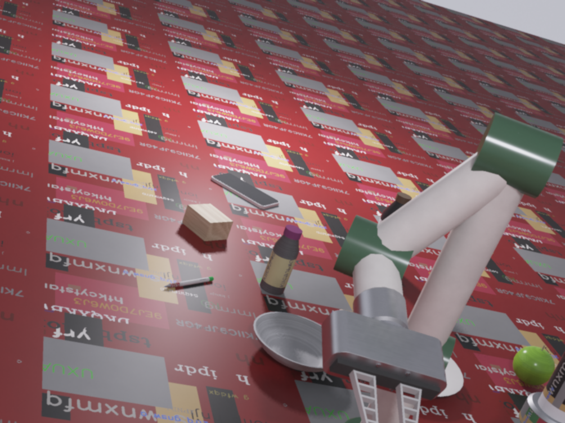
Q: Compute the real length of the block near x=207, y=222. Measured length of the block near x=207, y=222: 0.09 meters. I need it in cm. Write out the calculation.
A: Real span ≈ 9.0 cm (your figure)
So the length is 9.0 cm.
